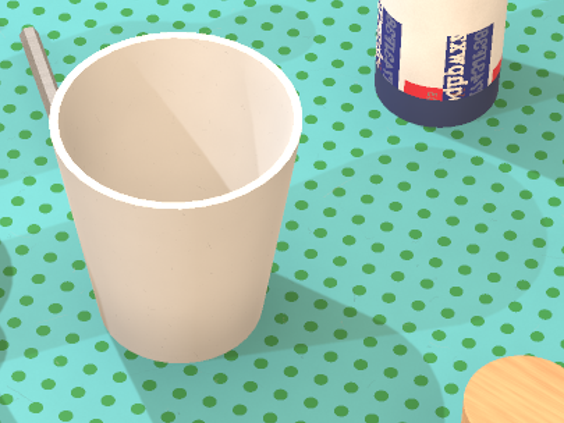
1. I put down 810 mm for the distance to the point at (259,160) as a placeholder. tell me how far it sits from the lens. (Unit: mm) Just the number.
903
